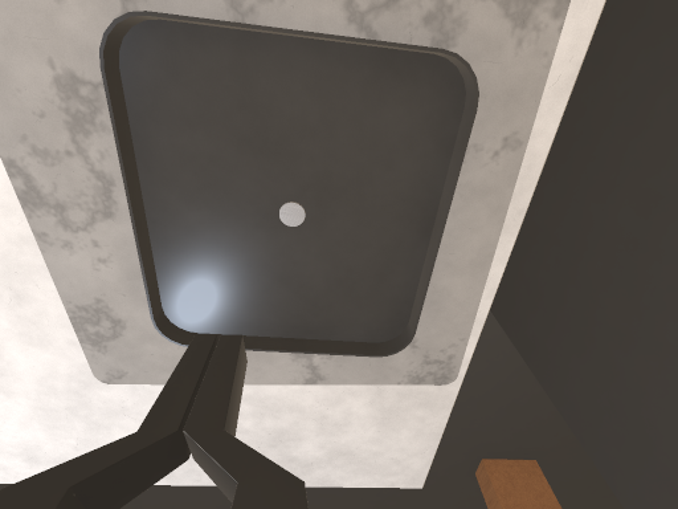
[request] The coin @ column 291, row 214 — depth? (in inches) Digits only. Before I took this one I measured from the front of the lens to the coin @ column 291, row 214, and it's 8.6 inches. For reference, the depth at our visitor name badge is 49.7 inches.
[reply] 8.6
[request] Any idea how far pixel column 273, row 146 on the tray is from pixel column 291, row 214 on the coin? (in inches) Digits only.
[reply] 1.7
